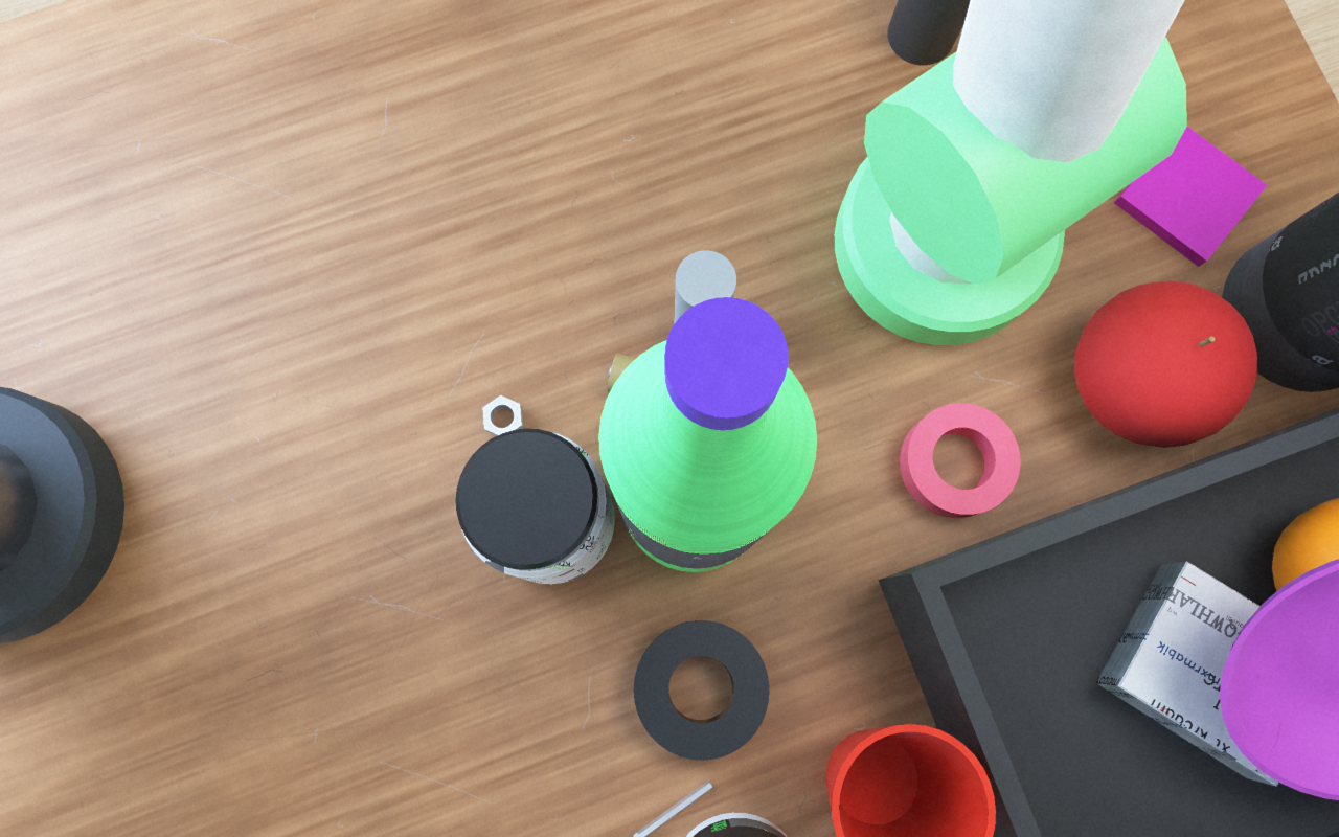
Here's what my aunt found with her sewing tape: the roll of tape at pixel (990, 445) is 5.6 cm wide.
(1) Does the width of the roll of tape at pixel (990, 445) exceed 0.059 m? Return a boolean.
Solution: false
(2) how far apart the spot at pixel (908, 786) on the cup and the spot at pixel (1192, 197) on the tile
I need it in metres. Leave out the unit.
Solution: 0.32
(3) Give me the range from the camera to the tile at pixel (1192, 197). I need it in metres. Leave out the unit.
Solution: 0.528
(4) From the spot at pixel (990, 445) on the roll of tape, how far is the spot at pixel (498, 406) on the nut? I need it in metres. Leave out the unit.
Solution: 0.234
